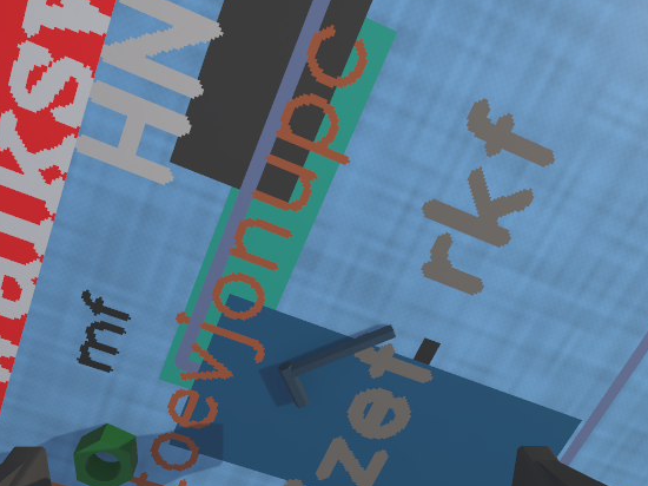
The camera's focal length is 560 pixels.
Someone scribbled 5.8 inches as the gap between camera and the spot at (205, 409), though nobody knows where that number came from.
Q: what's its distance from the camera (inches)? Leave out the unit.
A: 6.4
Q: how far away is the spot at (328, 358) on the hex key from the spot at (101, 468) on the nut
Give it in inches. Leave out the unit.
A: 3
